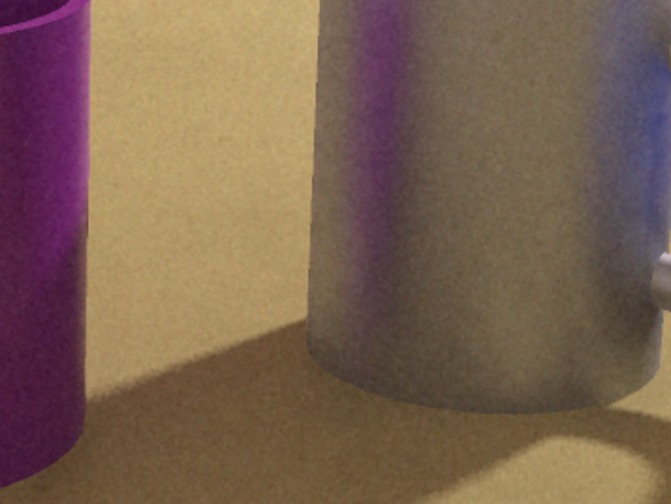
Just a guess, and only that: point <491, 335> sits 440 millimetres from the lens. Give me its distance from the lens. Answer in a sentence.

The camera depth at point <491, 335> is 453 millimetres.

